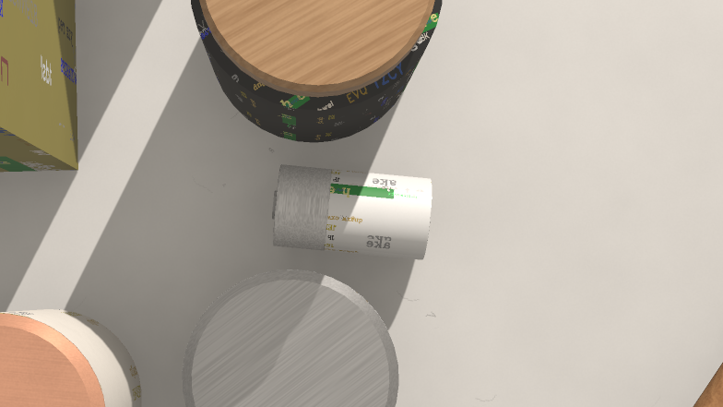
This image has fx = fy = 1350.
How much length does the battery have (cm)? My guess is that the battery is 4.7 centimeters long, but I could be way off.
6.1 centimeters
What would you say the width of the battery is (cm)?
3.2 centimeters
